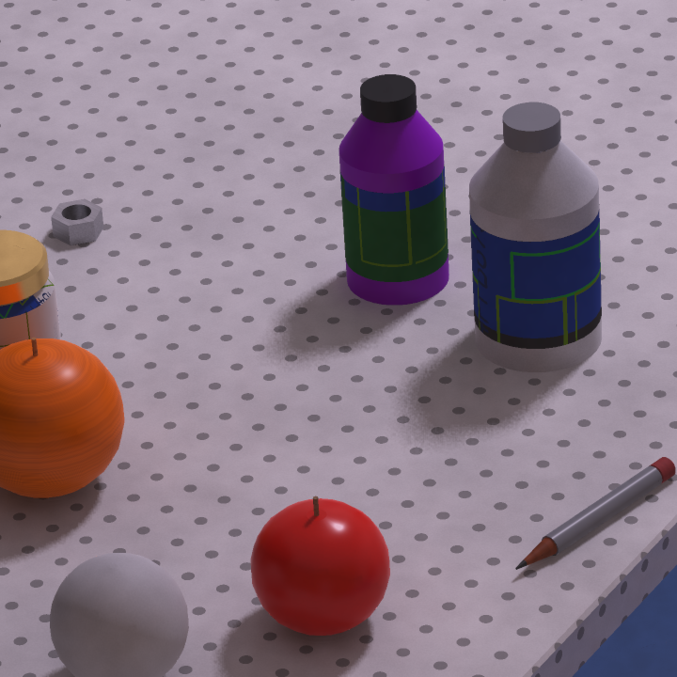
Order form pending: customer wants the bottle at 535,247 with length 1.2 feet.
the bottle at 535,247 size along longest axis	0.5 feet
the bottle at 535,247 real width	0.2 feet
